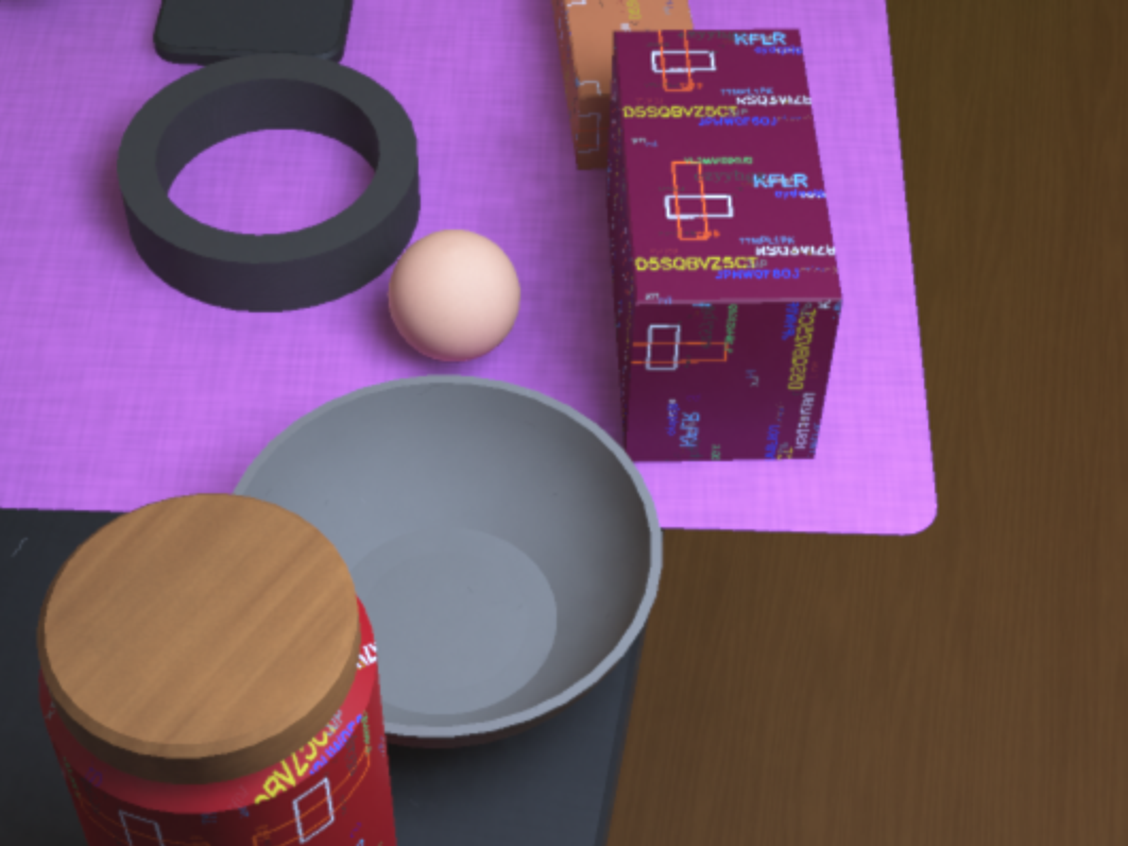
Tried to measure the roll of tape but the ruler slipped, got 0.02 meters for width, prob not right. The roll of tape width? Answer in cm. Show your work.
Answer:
Distance from the camera ≈ 70.1 cm
Opposite edges: (123, 191), (417, 175)
Apparent size = √((417 - 123)² + (191 - 175)²) = 294 px
Focal length ≈ 2080 px
Physical size = distance from the camera × apparent size / focal length = 70.1 × 294 / 2080 = 9.9 cm
